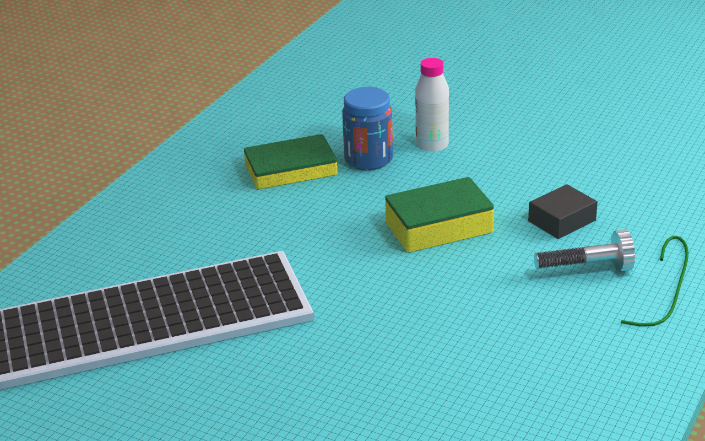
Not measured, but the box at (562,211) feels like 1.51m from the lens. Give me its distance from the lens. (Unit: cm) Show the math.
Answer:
Real size ~ 7.7 cm
Endpoints: (534, 224), (591, 197)
Size in the image = sqrt((591 - 534)**2 + (224 - 197)**2) = 63 px
Focal length ~ 1320 px
Depth = focal length * real size / size in the image = 1320 * 7.7 / 63 = 161.3 cm
